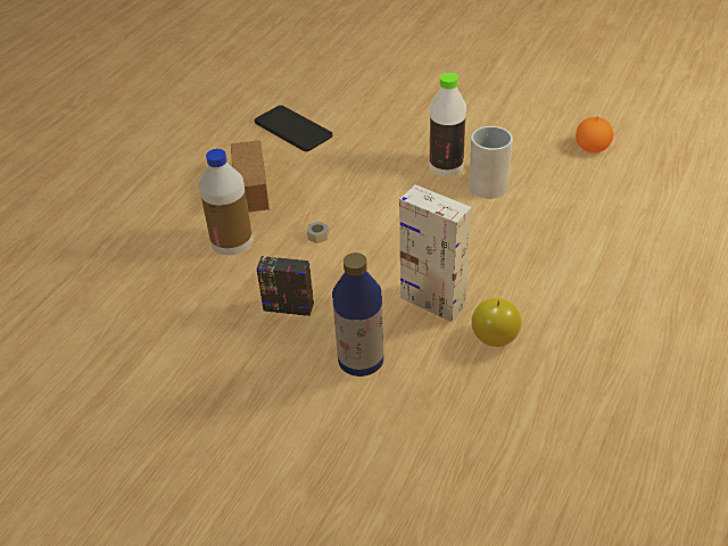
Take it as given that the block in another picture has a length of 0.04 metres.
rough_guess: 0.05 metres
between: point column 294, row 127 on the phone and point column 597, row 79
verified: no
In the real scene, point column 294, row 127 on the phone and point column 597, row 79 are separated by 0.62 metres, point to point.
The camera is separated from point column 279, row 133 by 1.65 metres.
